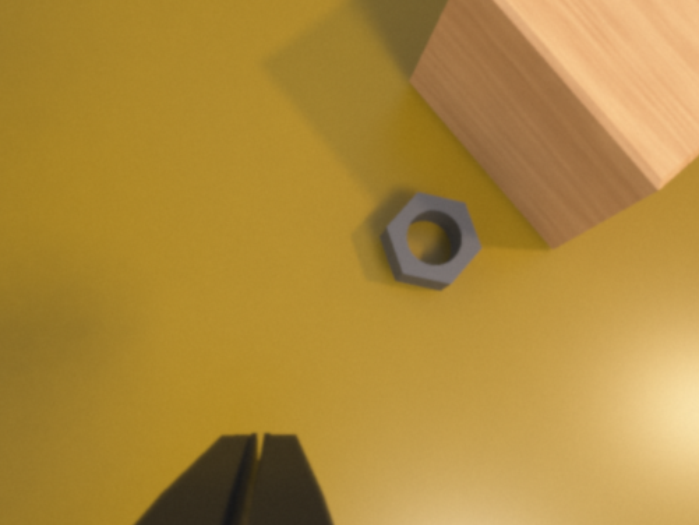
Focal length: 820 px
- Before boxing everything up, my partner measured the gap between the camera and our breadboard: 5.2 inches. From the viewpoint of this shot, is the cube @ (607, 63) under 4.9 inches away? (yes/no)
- no
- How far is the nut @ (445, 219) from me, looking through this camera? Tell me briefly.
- 7.5 inches from the camera.
